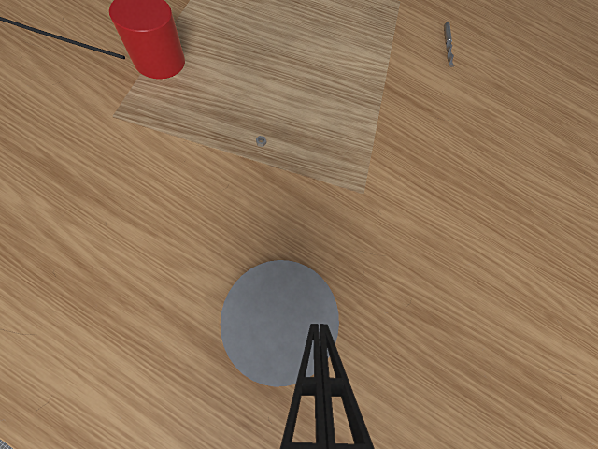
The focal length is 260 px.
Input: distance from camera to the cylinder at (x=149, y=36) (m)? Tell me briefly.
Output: About 0.242 m from the camera.
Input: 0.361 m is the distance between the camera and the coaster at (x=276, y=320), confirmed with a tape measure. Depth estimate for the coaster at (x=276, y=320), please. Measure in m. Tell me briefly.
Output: From what you told me, 0.361 m.
